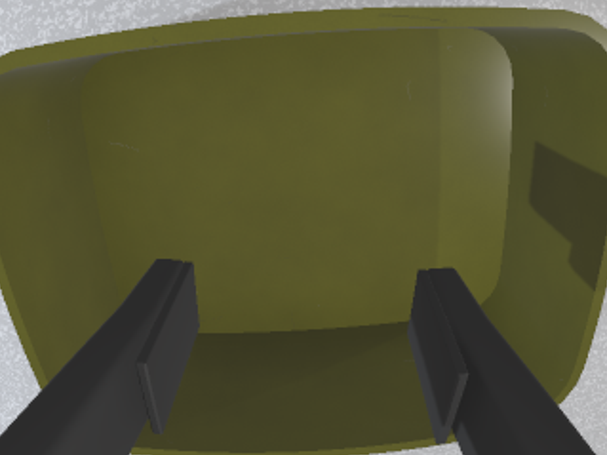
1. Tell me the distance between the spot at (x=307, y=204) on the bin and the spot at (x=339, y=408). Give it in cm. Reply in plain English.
Straight line: 9.2 centimetres.
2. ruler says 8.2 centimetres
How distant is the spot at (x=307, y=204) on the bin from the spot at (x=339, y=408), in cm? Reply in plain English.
Straight line: 8.2 centimetres.
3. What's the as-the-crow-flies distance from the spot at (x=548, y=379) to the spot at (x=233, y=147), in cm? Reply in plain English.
Straight line: 15.1 centimetres.
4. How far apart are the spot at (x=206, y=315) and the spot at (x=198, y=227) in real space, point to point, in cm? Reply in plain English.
It comes to 4.5 centimetres.
